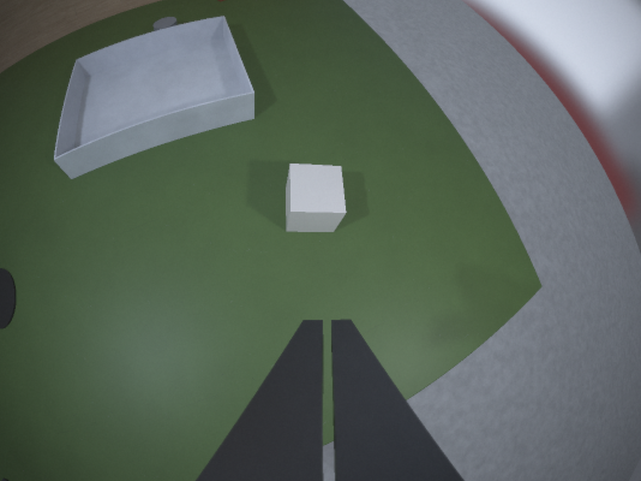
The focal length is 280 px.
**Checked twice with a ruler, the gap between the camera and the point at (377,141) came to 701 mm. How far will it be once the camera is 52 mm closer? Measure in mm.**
That comes to 649 mm.

